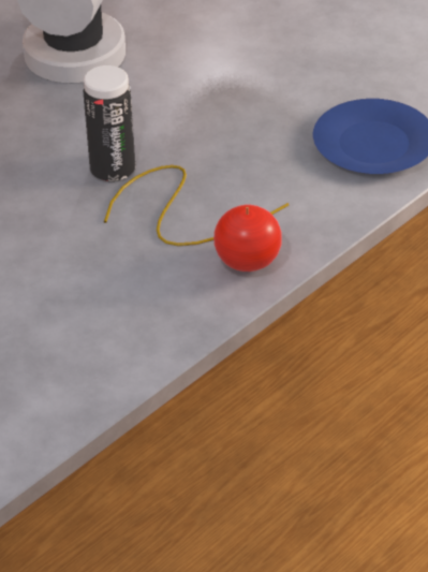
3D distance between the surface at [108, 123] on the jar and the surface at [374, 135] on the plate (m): 0.37
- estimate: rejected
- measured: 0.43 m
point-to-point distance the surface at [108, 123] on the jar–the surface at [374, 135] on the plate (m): 0.43
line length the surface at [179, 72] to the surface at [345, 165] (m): 0.38
